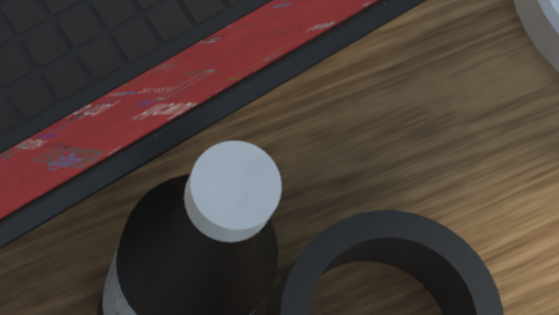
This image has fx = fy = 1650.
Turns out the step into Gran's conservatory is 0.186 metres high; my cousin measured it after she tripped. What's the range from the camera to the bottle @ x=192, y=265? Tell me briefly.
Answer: Seen from the camera, the bottle @ x=192, y=265 lies at a depth of 0.583 metres.
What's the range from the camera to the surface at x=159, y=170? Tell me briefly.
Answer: The surface at x=159, y=170 has a depth from the camera of 0.774 metres.
